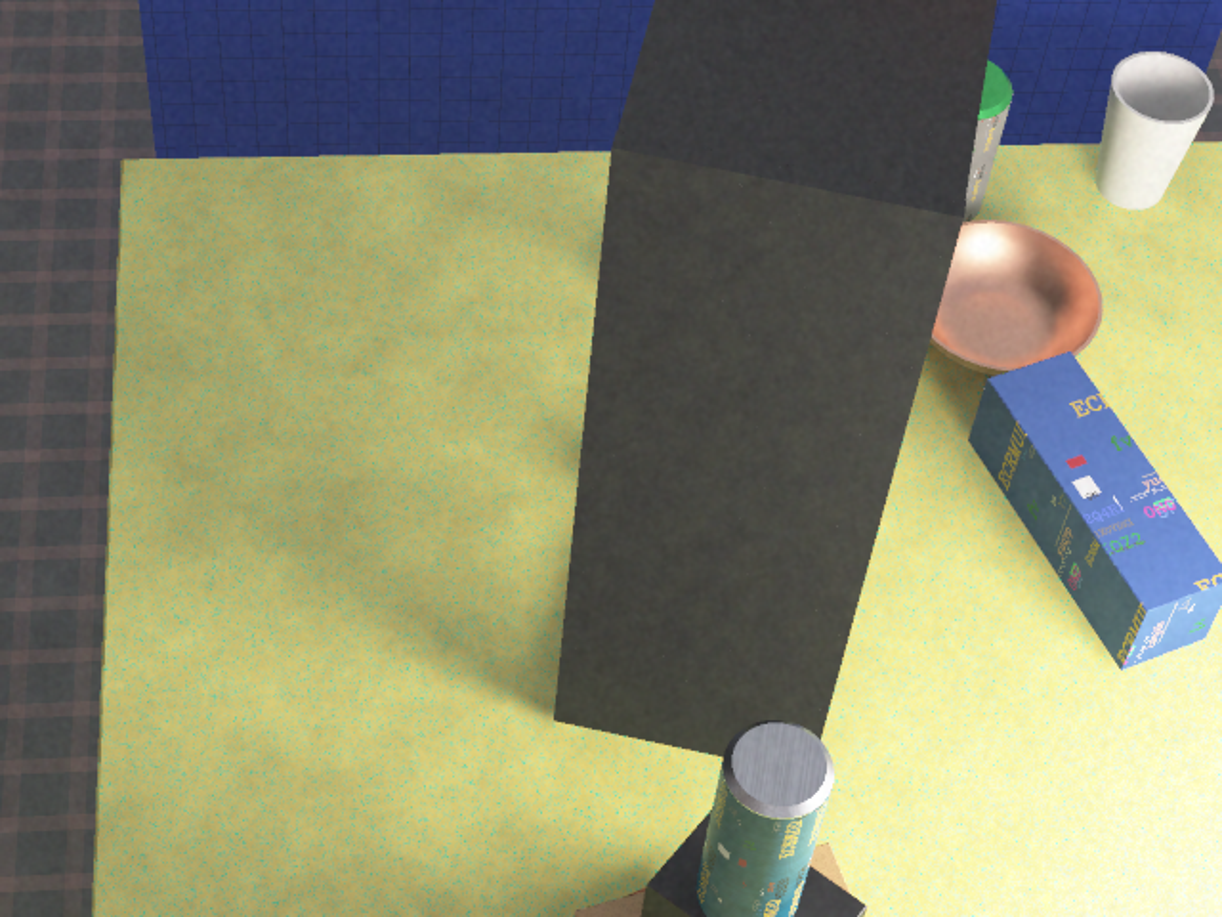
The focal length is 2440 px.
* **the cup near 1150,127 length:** 4.5 in
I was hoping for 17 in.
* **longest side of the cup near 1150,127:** 4.5 in
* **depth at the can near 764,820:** 44.9 in
